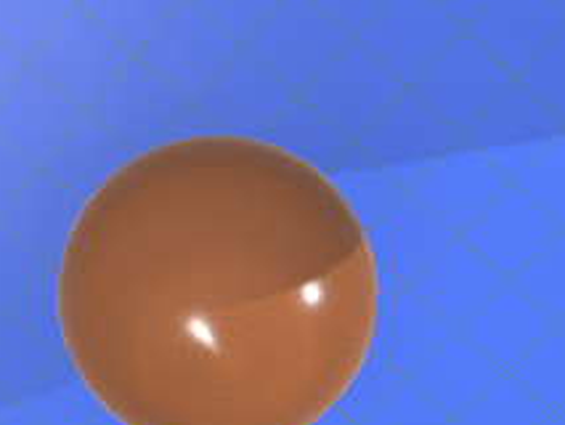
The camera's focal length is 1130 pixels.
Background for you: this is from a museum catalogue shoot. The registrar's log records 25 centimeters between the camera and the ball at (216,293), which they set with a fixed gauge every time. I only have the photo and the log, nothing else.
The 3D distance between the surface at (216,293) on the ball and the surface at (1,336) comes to 10.8 centimeters.
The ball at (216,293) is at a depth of 25 centimeters.
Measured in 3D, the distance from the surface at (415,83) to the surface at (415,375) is 8.9 centimeters.
